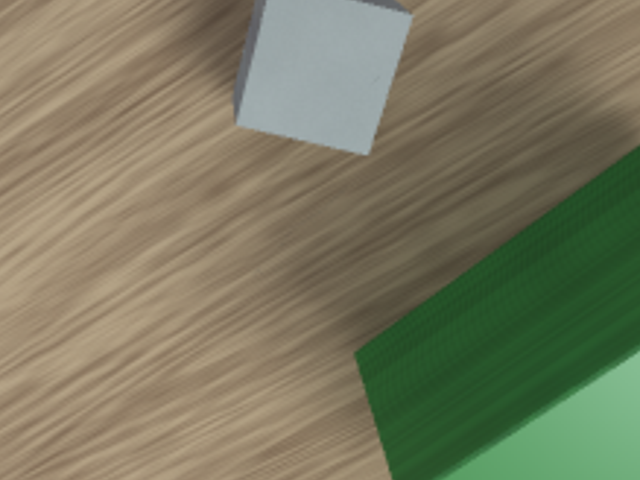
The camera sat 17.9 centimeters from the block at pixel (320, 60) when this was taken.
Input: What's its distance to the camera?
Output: 17.9 centimeters.
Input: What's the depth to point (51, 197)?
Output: 20.4 centimeters.
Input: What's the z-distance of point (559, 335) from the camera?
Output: 18.3 centimeters.
